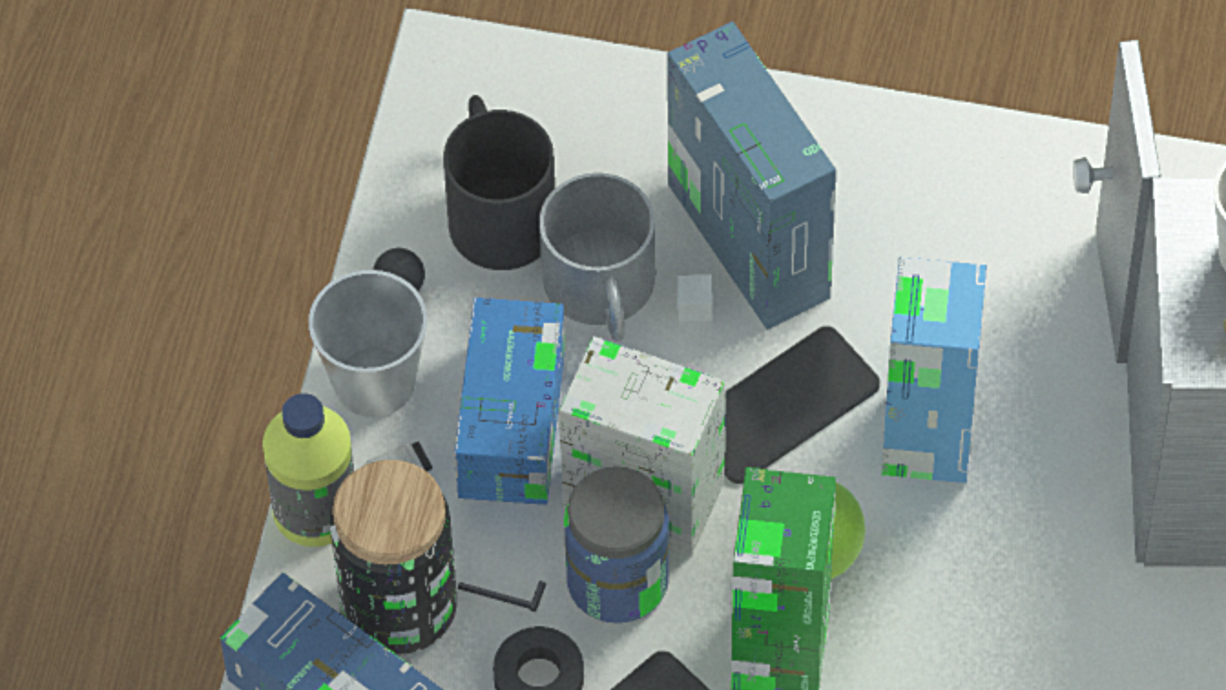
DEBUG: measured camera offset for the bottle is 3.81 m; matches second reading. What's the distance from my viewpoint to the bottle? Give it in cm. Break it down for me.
Depth = 381.0 cm (given)
So the depth is 381.0 cm.
